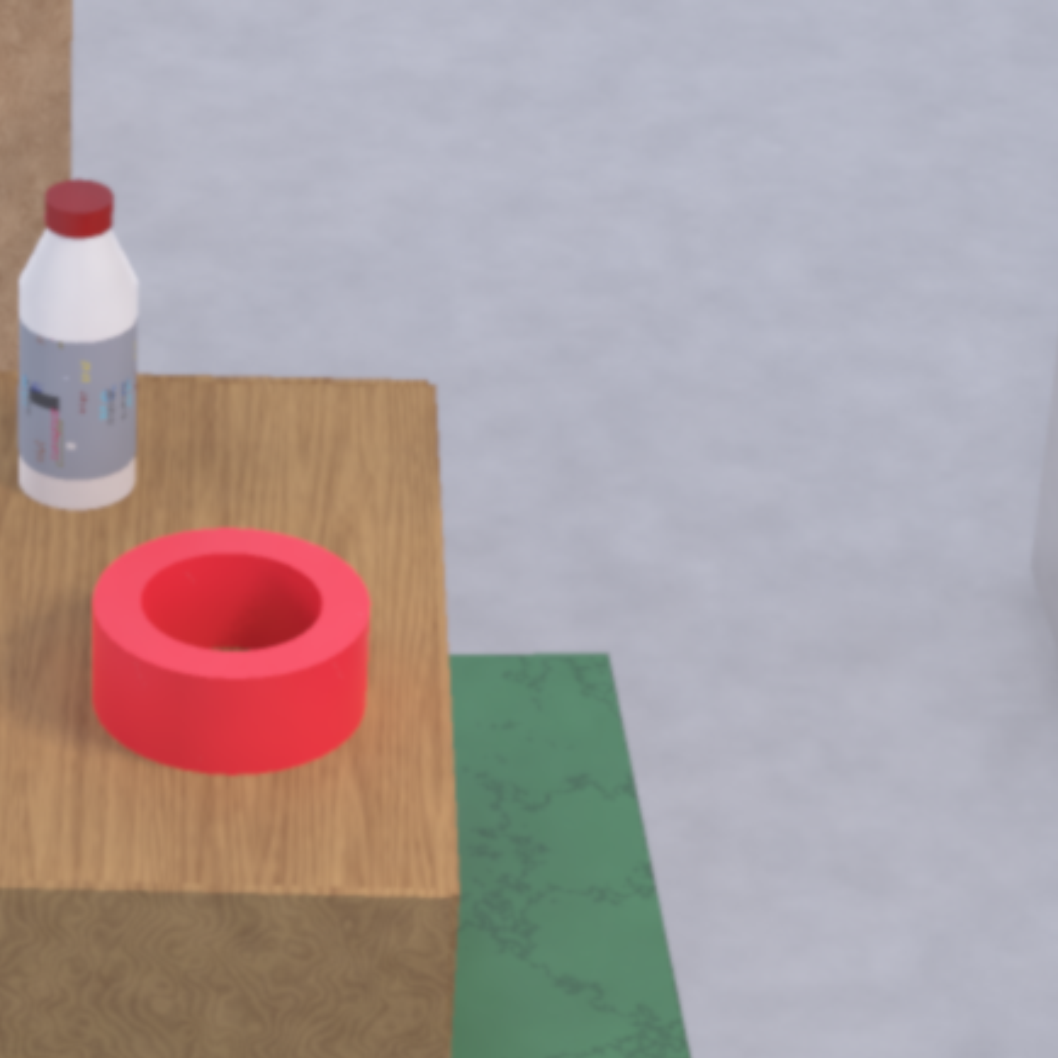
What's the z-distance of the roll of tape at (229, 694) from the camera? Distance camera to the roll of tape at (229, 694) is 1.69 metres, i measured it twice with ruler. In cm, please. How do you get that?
Distance from the camera ~ 169.0 cm (from the question)
There's nothing to calculate: the depth is 169.0 cm.
